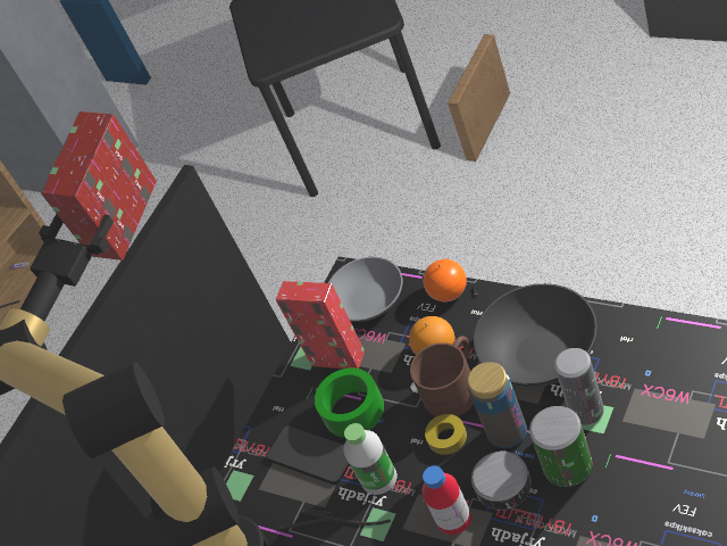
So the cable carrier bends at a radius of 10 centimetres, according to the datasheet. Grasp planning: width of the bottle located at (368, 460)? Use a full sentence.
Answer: The span of the bottle located at (368, 460) from edge to edge is 6 centimetres.
